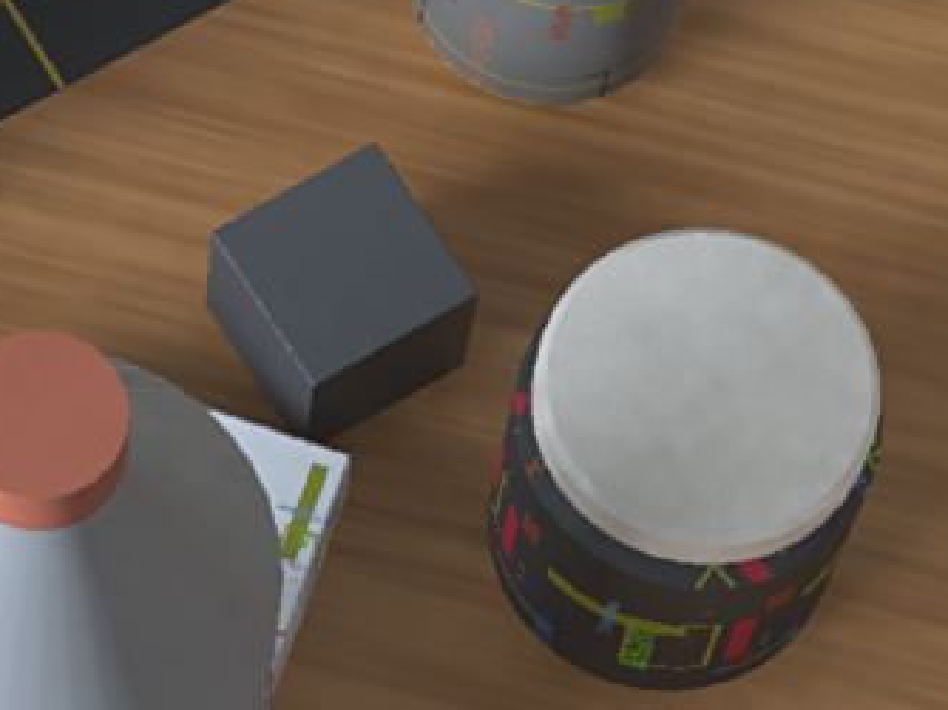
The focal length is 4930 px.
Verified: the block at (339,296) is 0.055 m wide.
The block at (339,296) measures 0.055 m across.
